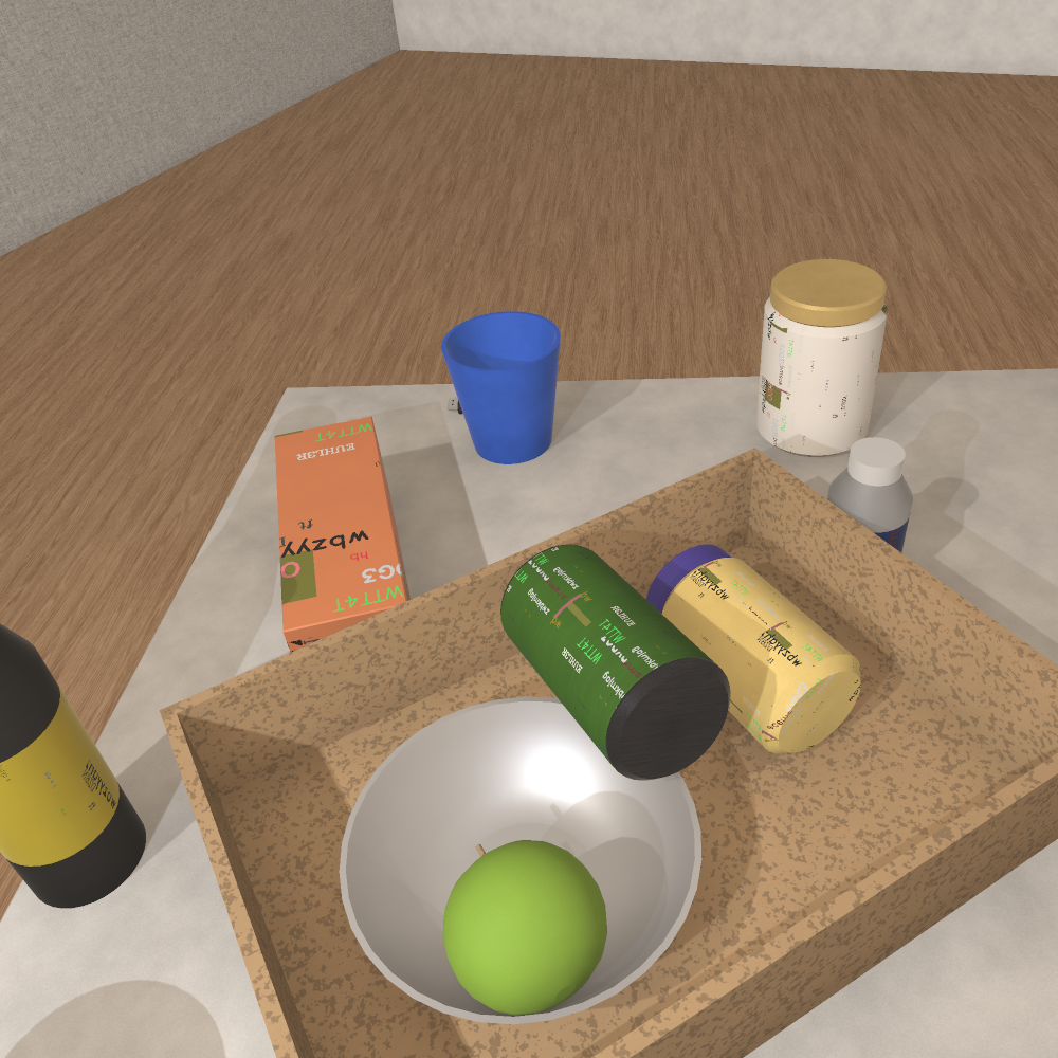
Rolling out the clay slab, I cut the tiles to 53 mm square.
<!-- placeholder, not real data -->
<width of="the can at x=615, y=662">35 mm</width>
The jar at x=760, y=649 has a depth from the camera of 494 mm.
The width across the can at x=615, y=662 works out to 63 mm.
